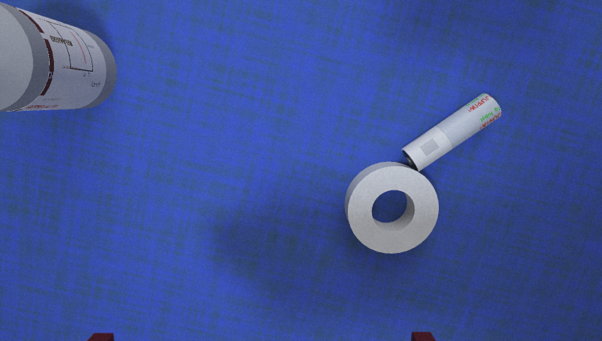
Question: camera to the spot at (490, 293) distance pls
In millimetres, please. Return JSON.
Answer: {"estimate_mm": 299}

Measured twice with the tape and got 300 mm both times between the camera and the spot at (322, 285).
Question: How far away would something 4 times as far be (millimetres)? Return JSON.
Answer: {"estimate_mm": 1200}

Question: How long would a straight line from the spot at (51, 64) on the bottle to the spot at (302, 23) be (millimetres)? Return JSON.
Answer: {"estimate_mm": 159}

